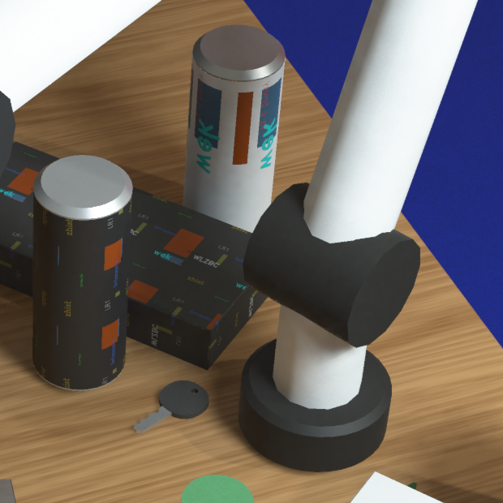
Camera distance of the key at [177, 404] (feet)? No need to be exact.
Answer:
4
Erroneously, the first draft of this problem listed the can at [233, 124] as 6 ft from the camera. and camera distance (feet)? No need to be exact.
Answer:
4
